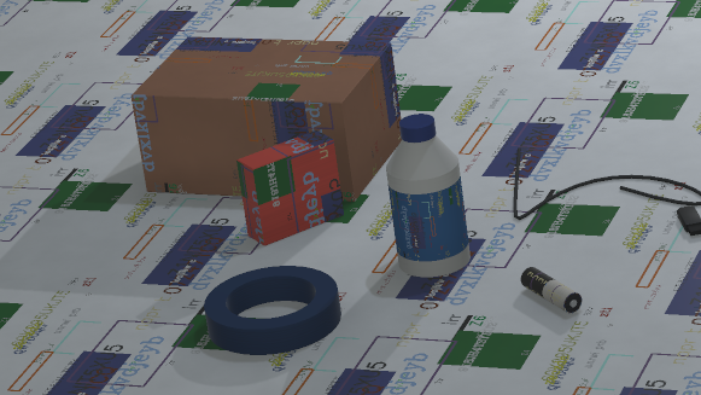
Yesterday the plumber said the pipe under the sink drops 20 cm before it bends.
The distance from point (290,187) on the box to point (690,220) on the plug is 35 cm.
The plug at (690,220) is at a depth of 280 cm.
